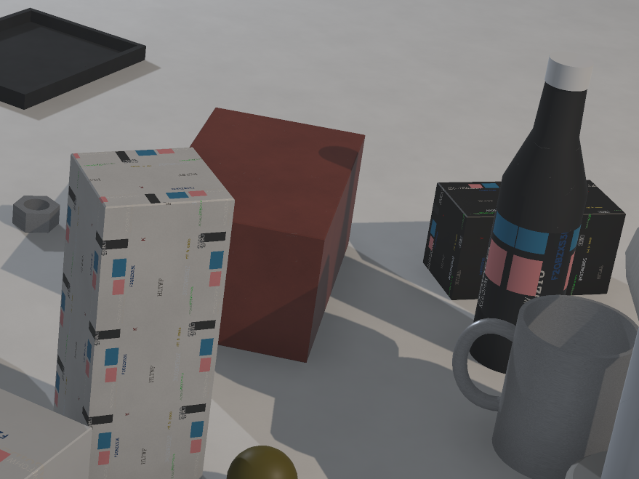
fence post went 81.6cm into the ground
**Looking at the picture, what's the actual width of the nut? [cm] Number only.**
3.7

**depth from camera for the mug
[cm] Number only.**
96.3

